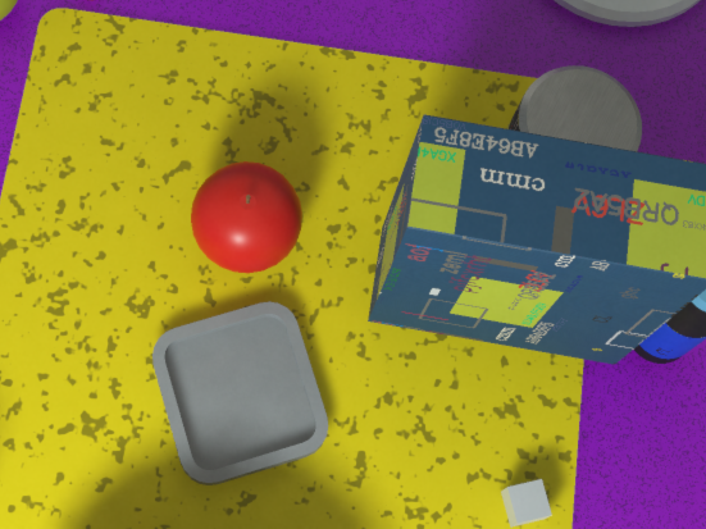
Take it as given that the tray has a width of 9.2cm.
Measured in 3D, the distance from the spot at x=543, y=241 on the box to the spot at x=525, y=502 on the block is 21.4cm.
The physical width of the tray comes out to 9.2cm.
